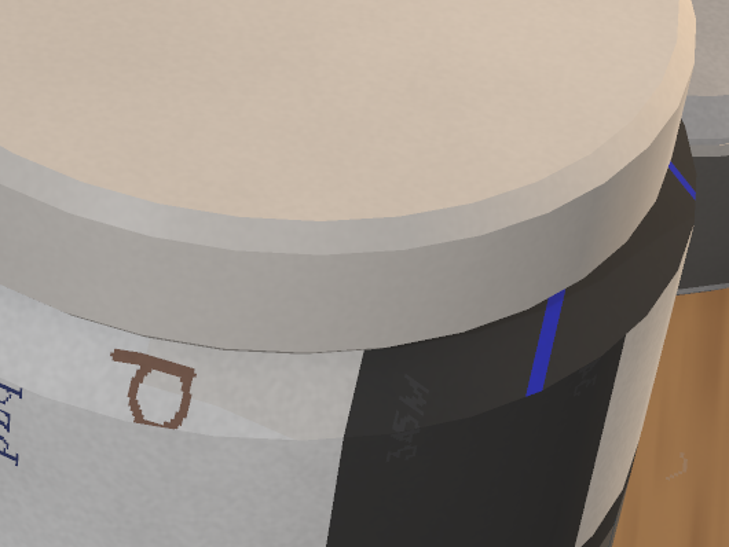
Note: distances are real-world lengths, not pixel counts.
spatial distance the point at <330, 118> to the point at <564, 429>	38 mm
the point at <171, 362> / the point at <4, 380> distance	15 mm
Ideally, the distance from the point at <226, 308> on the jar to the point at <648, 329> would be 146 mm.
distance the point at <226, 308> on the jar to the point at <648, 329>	47 mm
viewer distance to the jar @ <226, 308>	243 mm
